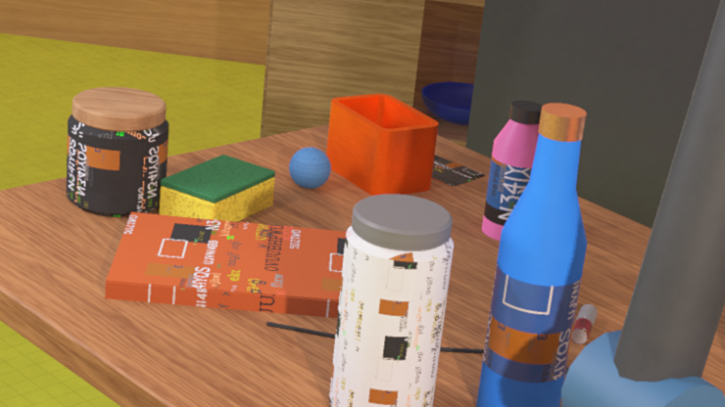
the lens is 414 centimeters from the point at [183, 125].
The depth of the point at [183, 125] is 414 centimeters.
